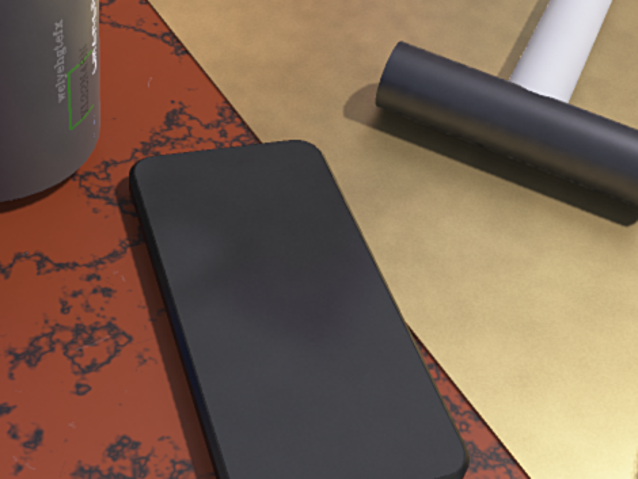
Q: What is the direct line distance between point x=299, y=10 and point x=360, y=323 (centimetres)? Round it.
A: 18 centimeters
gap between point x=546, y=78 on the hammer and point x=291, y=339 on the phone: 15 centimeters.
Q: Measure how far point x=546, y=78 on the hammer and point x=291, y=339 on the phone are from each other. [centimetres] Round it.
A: 15 centimeters
